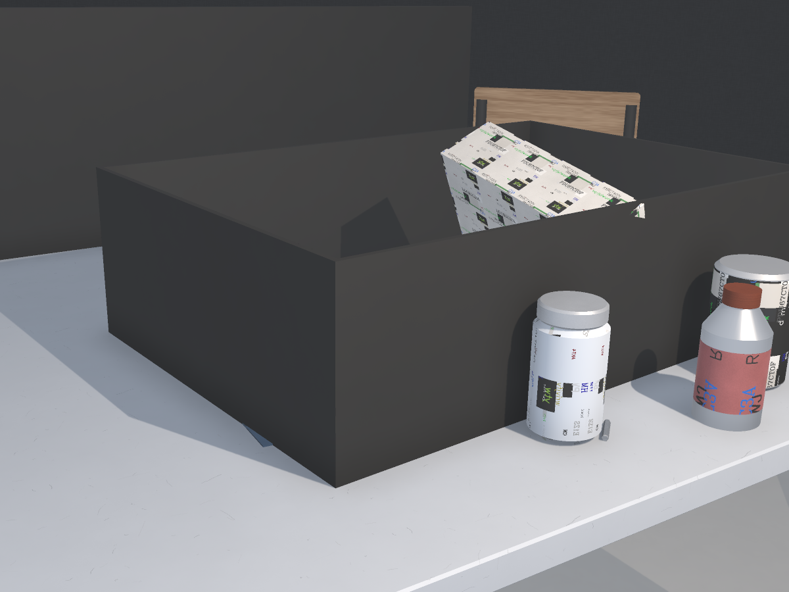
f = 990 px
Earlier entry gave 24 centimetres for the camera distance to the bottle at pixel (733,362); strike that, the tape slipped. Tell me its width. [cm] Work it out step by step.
Depth ≈ 80.8 cm
Edge pixels: (698, 352), (769, 361)
Size in pixels = sqrt((769 - 698)^2 + (361 - 352)^2) = 72 px
True size = depth * size in pixels / focal length = 80.8 * 72 / 990 = 5.9 cm
